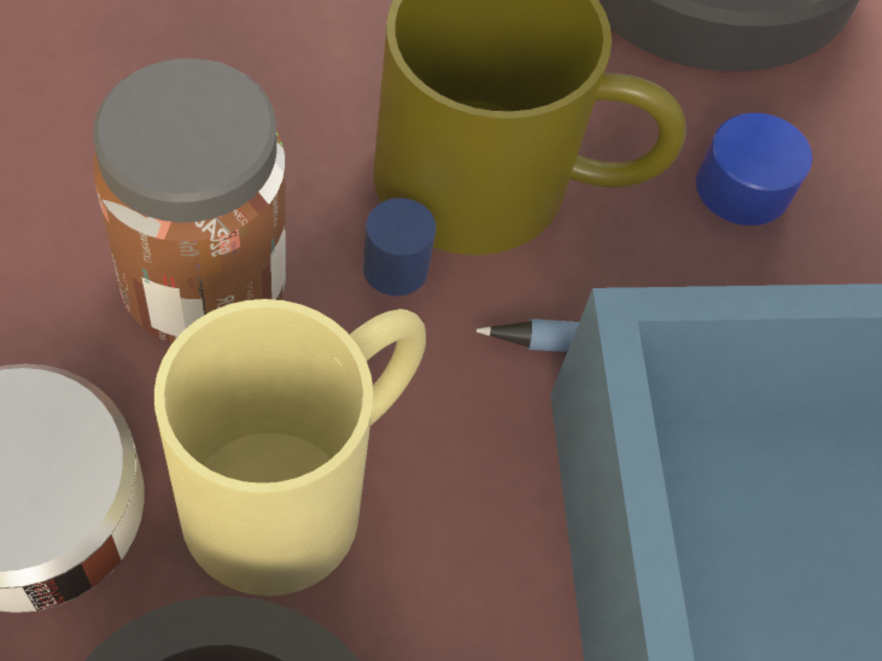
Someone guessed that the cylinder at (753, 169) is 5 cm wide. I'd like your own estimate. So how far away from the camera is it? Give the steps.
Actual size ~ 3.8 cm
Edge pixels: (711, 144), (794, 193)
Size in pixels = sqrt((794 - 711)**2 + (193 - 144)**2) = 96 px
Focal length ~ 1220 px
Distance from the camera = focal length * actual size / size in pixels = 1220 * 3.8 / 96 = 48.3 cm
